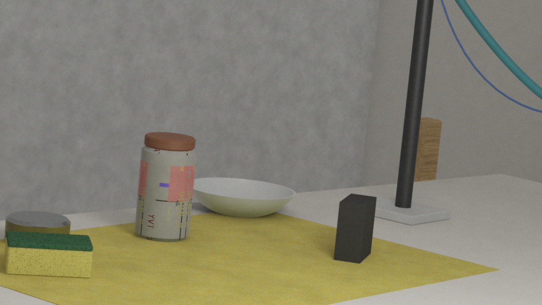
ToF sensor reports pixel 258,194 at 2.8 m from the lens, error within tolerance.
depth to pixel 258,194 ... 2.8 m
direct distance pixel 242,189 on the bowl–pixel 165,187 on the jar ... 0.37 m
